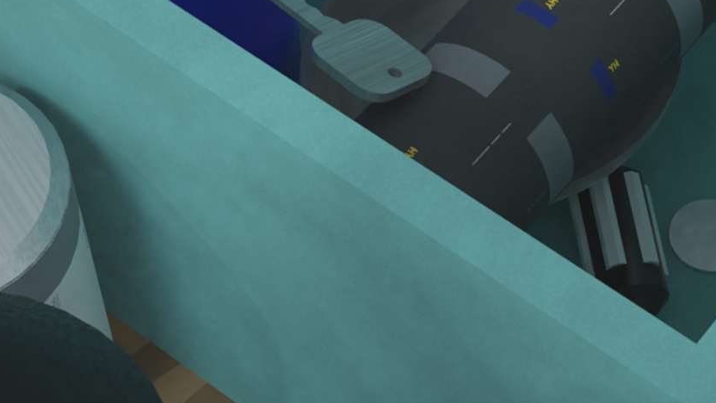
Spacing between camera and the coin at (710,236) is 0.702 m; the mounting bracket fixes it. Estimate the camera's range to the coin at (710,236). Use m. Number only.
0.702
